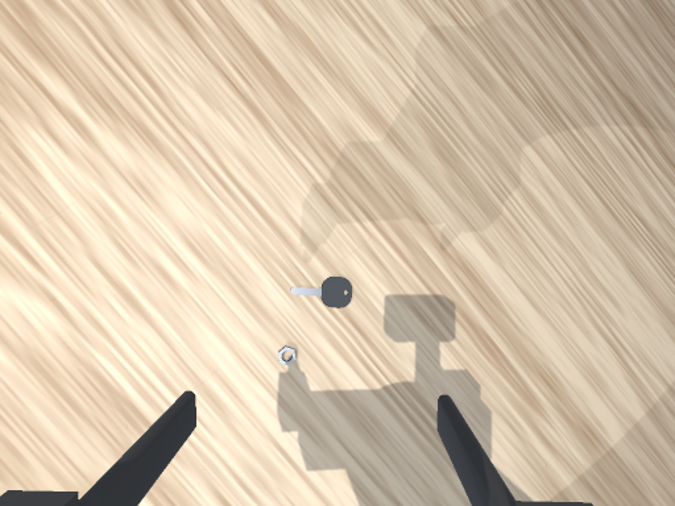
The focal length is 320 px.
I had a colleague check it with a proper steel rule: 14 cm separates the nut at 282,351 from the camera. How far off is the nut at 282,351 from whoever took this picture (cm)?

14 centimetres

